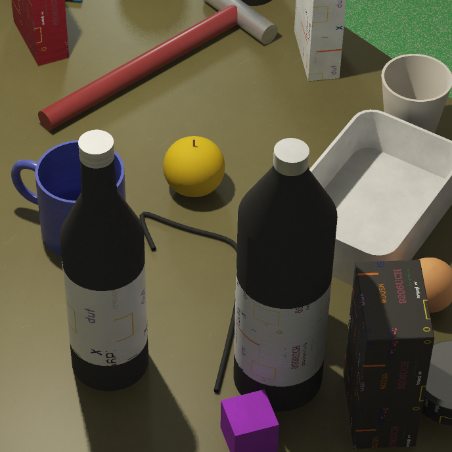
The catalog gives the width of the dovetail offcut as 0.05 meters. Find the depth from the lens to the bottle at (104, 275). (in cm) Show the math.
Physical size: about 7.4 cm
Edges: (62, 263), (144, 257)
Size in the image = sqrt((144 - 62)^2 + (263 - 257)^2) = 82 px
Focal length: about 1600 px
Depth = focal length * physical size / size in the image = 1600 * 7.4 / 82 = 144.4 cm
